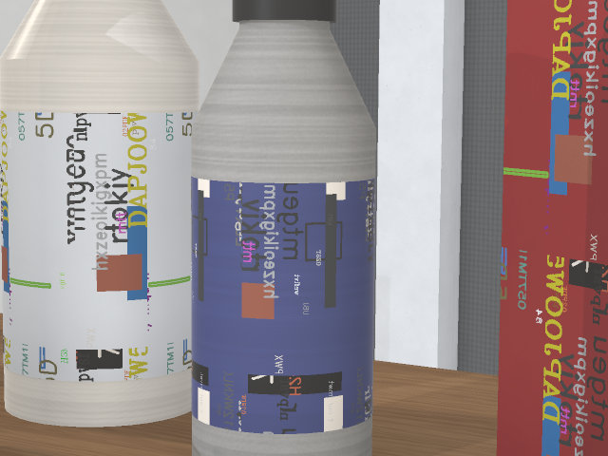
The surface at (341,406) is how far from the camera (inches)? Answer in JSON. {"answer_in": 14.8}
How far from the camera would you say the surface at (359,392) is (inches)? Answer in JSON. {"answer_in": 15.1}
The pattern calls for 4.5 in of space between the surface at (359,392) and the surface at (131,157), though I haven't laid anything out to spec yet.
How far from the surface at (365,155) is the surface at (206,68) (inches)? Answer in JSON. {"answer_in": 117.1}
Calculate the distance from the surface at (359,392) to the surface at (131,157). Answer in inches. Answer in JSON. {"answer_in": 4.3}
